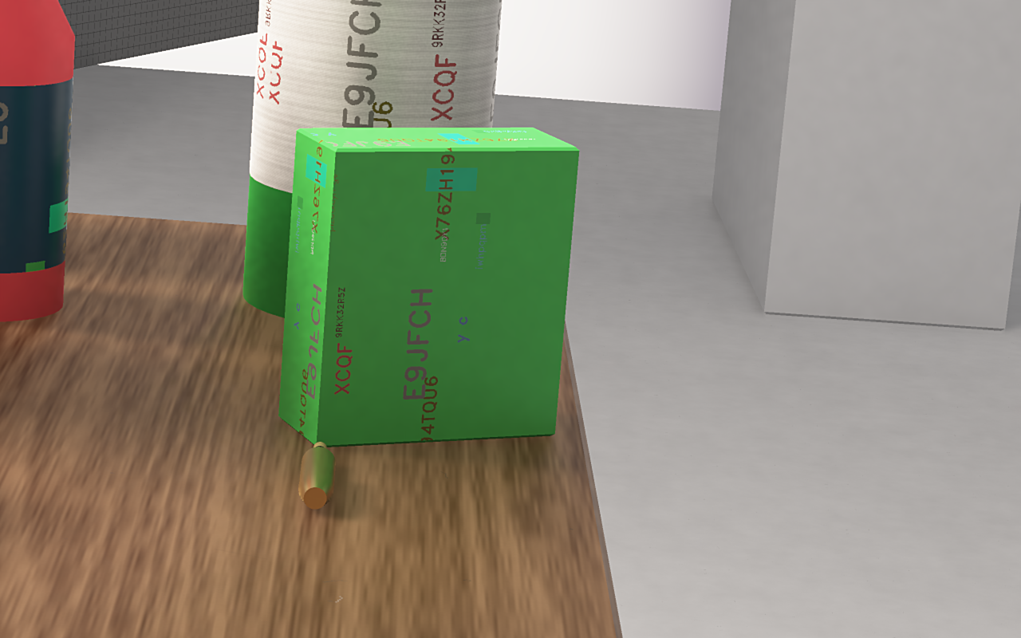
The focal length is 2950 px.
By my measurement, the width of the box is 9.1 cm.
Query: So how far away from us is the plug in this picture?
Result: about 87.6 cm
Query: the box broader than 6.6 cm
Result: yes
